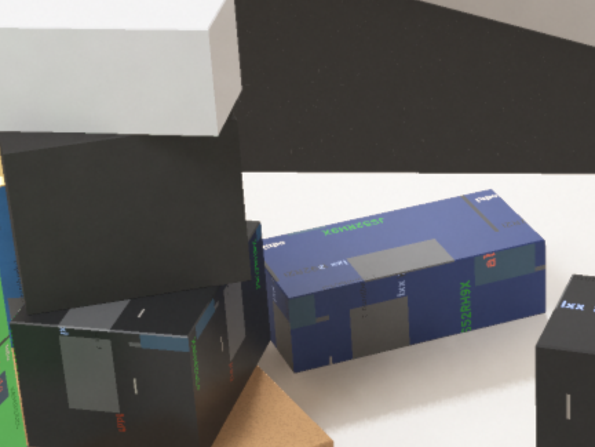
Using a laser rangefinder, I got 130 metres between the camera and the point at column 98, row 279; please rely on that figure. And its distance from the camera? About 1.143 metres, going by the photo. Is 130 metres a typo?
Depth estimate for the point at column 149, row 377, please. 1.132 metres
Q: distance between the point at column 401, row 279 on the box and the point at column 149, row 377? 0.241 metres
